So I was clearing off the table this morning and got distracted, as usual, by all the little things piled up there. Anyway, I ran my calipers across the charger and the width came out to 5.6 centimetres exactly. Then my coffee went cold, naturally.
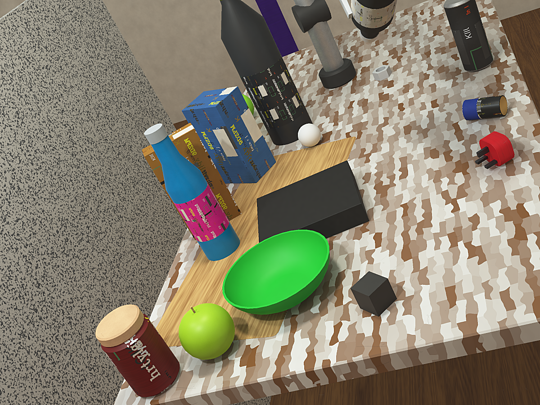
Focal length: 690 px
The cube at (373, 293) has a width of 5 centimetres.
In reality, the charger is 5.6 centimetres wide.
